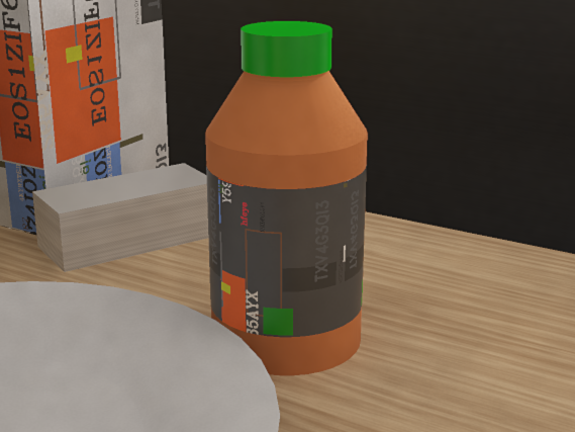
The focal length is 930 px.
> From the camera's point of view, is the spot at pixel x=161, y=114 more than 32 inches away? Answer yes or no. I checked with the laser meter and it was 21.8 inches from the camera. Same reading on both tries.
no
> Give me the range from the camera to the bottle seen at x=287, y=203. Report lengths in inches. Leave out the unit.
13.3
